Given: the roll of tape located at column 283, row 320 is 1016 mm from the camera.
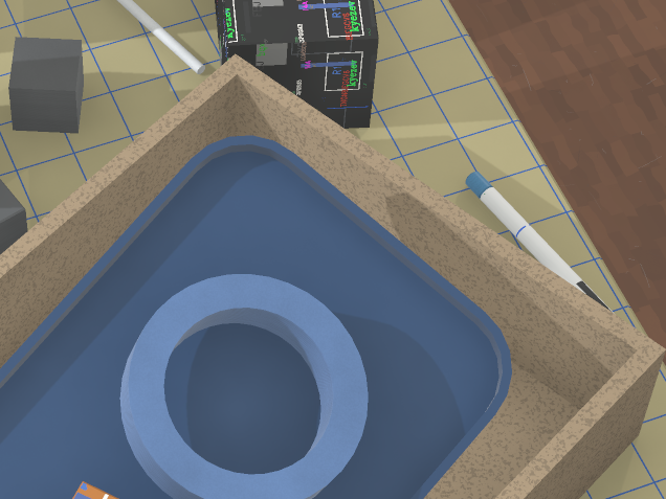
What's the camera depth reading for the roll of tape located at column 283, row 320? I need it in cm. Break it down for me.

Distance from the camera ≈ 101.6 cm (from the question)
No estimate is needed, so the answer is 101.6 cm.
